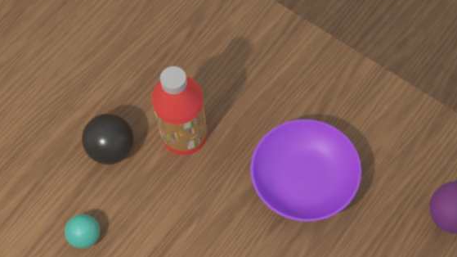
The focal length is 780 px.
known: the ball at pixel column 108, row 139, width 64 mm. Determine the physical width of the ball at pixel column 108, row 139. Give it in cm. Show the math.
Actual size = 6.4 cm (your figure)
There's nothing to calculate: the width is 6.4 cm.
